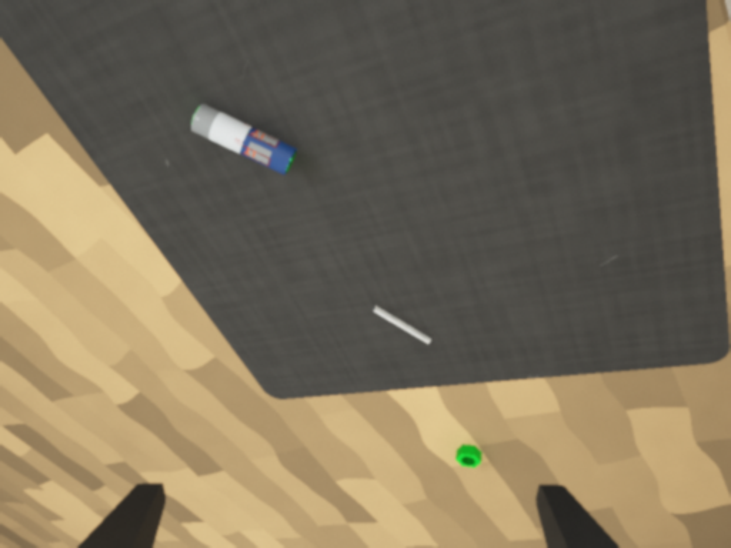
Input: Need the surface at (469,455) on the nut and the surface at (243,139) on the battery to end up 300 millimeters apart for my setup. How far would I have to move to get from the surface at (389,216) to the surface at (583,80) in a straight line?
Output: The vector from the surface at (389,216) to the surface at (583,80) has a length of 113 millimeters.
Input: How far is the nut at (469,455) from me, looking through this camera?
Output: The nut at (469,455) has a depth from the camera of 421 millimeters.
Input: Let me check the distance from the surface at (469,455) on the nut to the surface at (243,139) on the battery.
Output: The direct distance between the surface at (469,455) on the nut and the surface at (243,139) on the battery works out to 272 millimeters.
